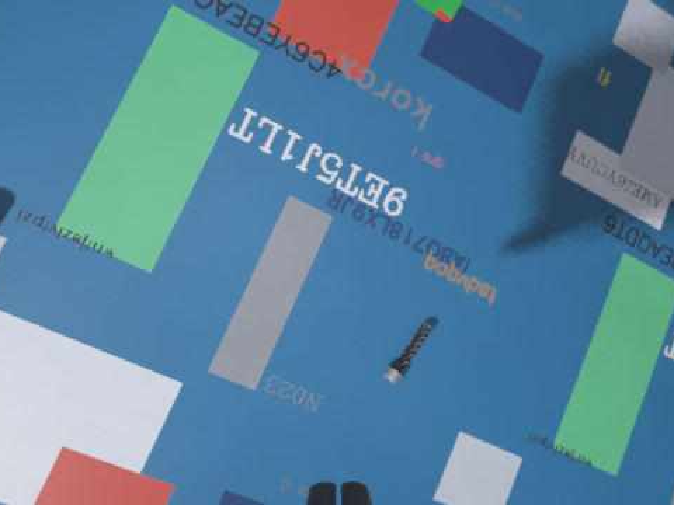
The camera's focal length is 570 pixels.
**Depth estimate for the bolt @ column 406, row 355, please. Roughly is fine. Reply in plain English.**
24 cm, roughly.

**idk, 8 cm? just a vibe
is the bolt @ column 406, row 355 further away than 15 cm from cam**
Yes.

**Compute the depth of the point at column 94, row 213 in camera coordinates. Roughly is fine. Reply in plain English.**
22 cm, roughly.

